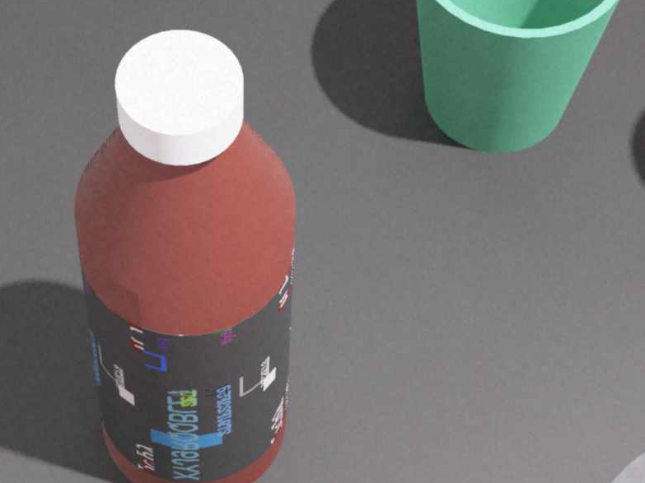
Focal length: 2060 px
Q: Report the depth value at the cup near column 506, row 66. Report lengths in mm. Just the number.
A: 641
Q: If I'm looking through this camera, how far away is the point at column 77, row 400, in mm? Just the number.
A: 645
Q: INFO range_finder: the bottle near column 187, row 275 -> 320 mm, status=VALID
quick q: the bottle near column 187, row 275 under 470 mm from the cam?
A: Yep.
